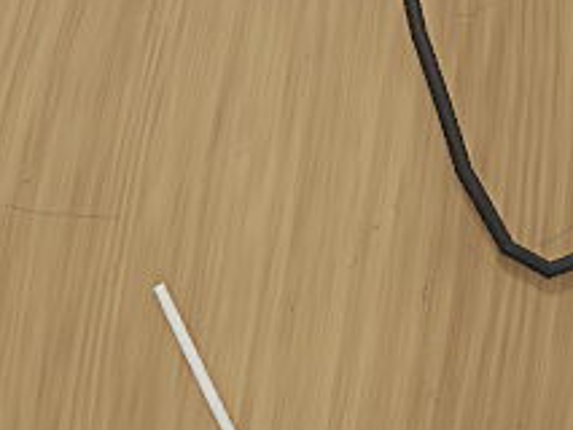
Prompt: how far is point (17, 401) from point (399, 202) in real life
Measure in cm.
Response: 16 cm

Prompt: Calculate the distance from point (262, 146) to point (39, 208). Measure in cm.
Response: 8.6 cm

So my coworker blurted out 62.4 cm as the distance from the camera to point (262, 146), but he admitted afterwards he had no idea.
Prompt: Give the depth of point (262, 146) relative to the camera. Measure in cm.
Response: 24.9 cm

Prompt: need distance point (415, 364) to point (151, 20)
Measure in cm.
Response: 16.7 cm

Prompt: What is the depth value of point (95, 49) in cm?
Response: 25.3 cm

